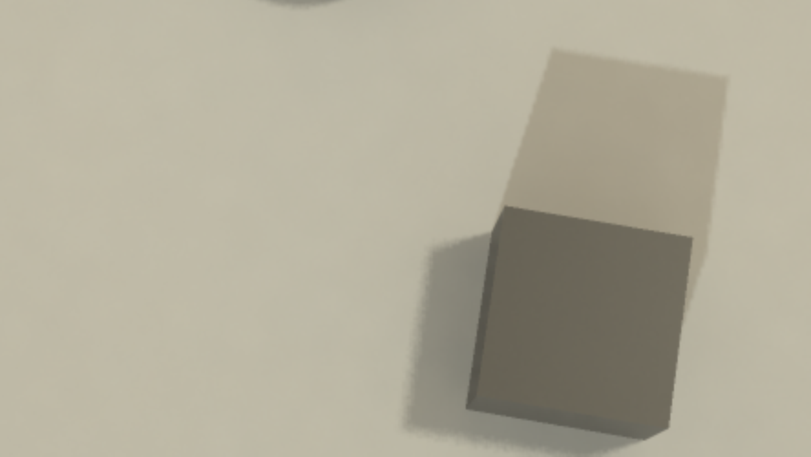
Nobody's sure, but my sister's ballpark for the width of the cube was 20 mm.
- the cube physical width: 30 mm
